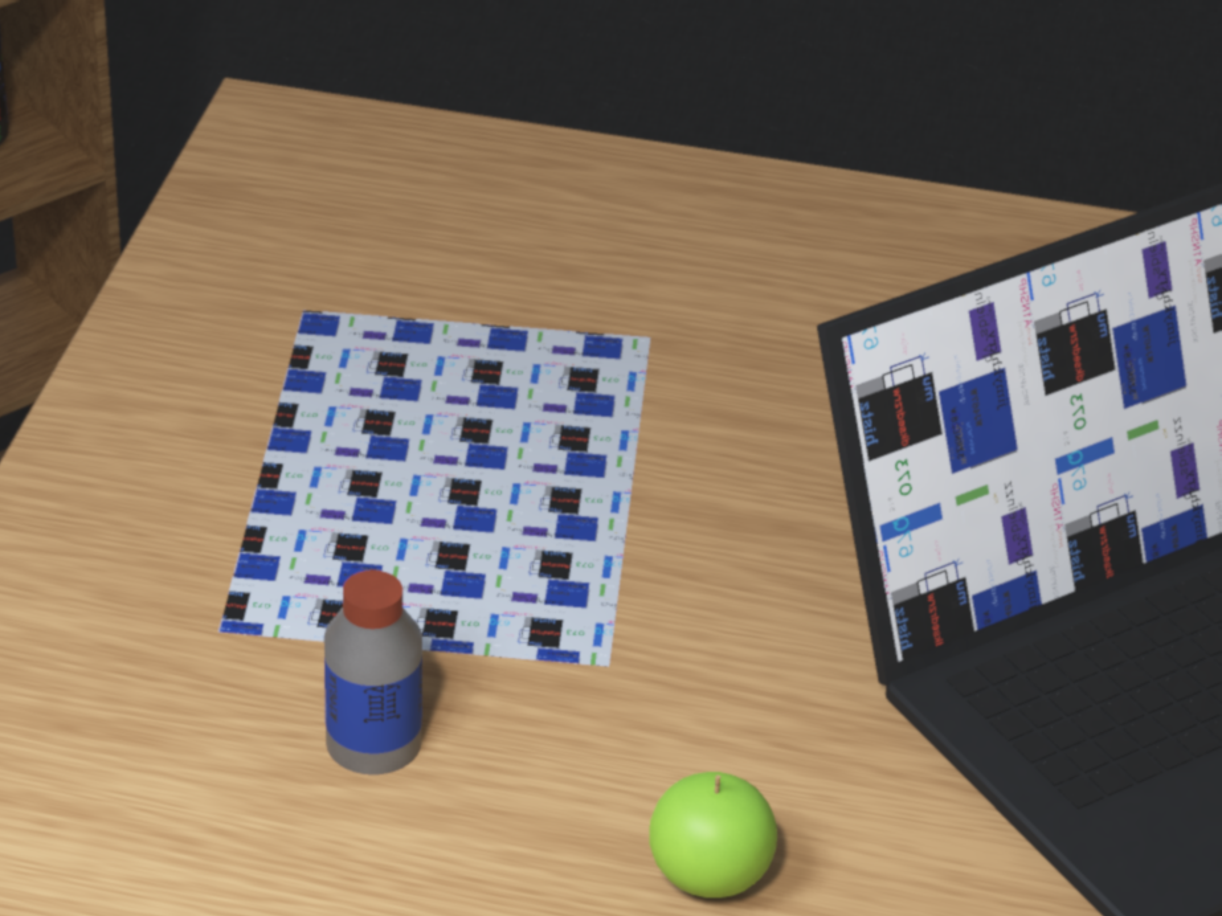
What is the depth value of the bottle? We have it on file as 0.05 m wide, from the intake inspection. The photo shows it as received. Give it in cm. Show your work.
True size ~ 5.0 cm (as stated)
Opposite edges: (325, 672), (421, 672)
Apparent size = 421 - 325 = 96 px
Focal length ~ 3310 px
Depth = focal length * true size / apparent size = 3310 * 5.0 / 96 = 172.4 cm
